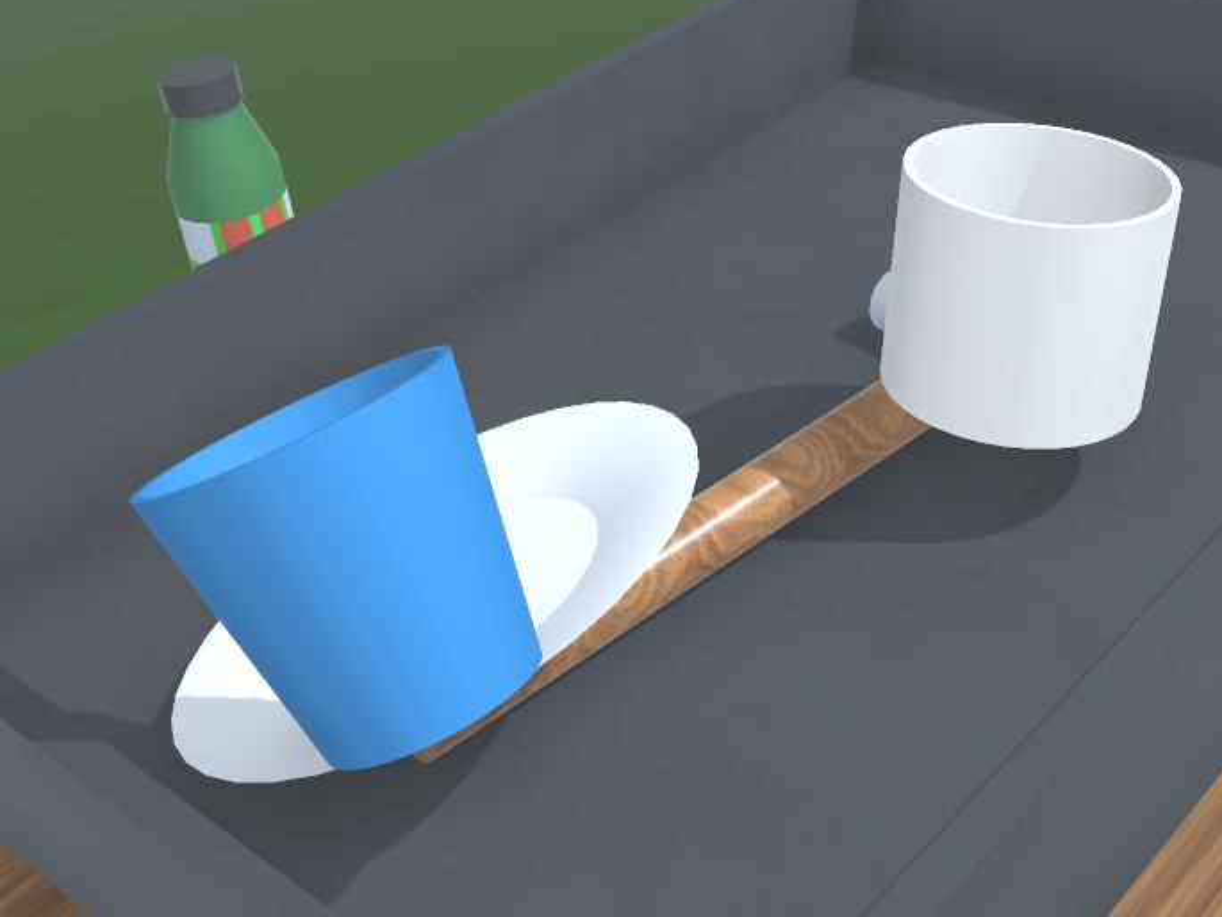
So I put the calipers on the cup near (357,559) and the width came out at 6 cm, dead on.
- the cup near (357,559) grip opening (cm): 6
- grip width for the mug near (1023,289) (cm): 7
